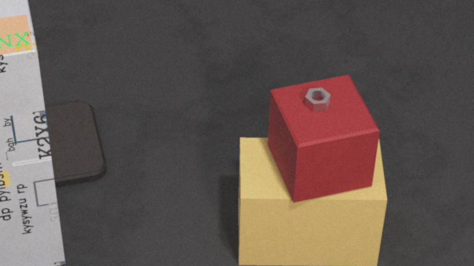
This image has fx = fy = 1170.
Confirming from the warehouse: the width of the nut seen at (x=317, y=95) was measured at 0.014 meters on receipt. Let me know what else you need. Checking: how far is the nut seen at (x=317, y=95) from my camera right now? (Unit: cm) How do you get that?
True size = 1.4 cm, as given
Edge pixels: (305, 100), (329, 100)
Apparent size = 329 - 305 = 24 px
Depth = focal length * true size / apparent size = 1170 * 1.4 / 24 = 68.2 cm
